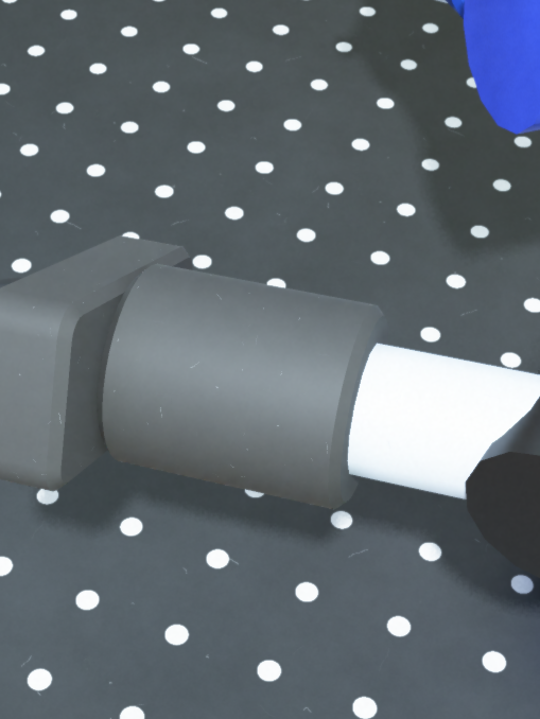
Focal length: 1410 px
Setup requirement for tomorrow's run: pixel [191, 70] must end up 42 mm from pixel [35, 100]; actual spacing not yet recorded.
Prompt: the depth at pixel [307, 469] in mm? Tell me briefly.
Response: Estimated at 418 mm.

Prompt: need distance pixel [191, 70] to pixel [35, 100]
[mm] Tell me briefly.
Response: Around 97 mm, point to point.

